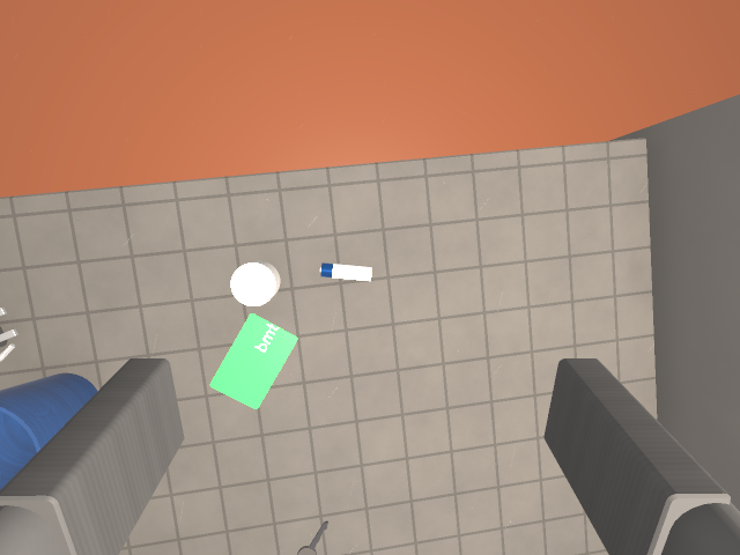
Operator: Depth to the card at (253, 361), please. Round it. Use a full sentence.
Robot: The card at (253, 361) is at a depth of 42cm.
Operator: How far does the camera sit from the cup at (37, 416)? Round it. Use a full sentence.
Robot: The camera sees the cup at (37, 416) at a depth of 32cm.
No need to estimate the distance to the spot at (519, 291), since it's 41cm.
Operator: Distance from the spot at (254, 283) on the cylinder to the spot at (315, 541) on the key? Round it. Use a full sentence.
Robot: The spot at (315, 541) on the key and the spot at (254, 283) on the cylinder are 27cm apart.
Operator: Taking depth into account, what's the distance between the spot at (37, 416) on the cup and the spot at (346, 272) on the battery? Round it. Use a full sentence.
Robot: The spot at (37, 416) on the cup and the spot at (346, 272) on the battery are 25cm apart.
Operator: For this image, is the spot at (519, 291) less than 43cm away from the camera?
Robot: yes
